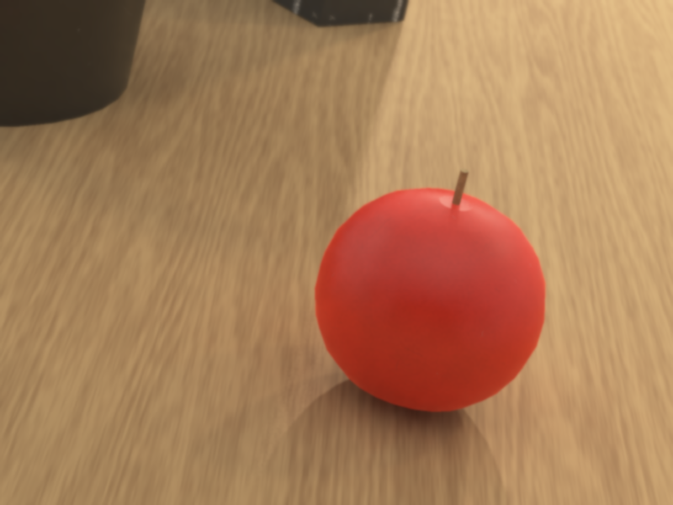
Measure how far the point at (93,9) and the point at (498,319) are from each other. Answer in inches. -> About 9 inches.
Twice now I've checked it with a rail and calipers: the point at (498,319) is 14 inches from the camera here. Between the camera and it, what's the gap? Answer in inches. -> 14 inches.
